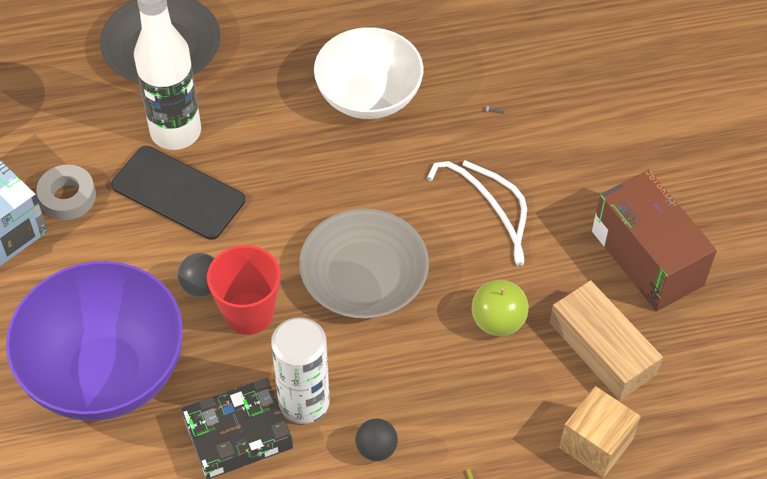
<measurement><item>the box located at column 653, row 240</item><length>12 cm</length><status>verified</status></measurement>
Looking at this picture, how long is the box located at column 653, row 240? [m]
0.12 metres.
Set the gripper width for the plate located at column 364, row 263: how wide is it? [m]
~0.12 metres.
